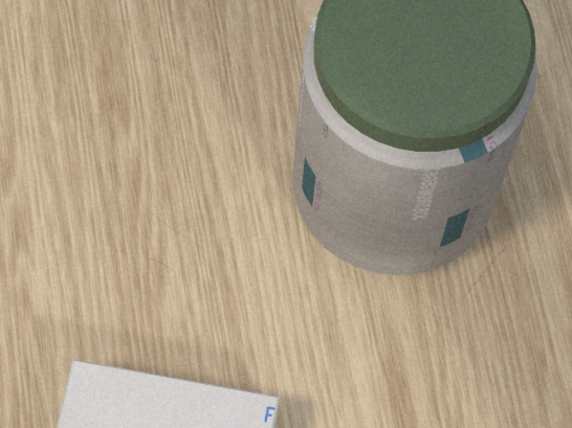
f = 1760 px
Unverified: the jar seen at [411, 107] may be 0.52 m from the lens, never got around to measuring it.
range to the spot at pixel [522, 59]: 0.62 m
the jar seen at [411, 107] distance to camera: 0.62 m
